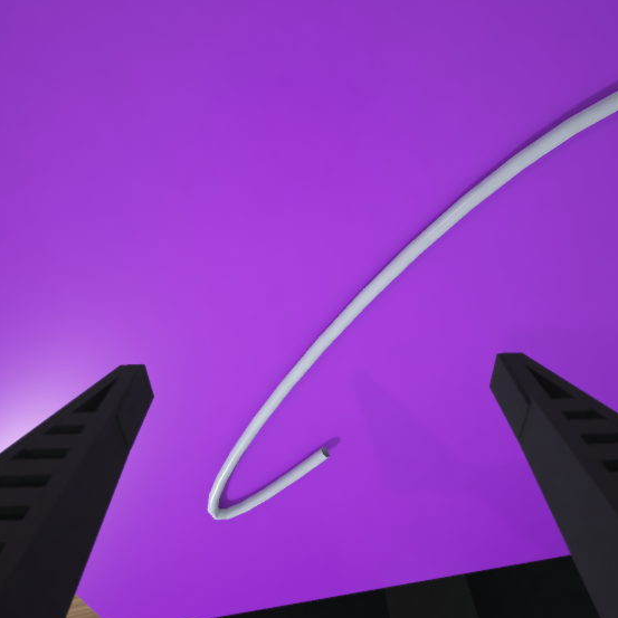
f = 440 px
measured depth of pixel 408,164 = 6.7 inches.
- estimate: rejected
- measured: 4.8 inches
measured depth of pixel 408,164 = 4.8 inches.
